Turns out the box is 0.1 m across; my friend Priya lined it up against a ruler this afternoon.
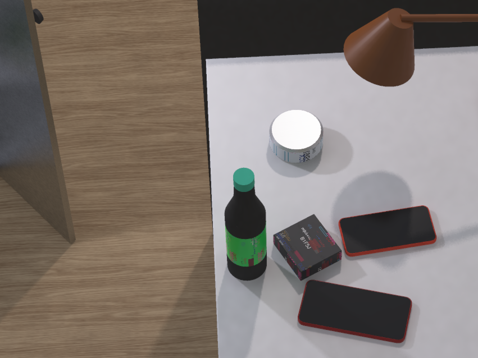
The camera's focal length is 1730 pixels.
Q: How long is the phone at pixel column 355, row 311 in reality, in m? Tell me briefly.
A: It's 0.21 m long.
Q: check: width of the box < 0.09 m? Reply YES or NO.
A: NO
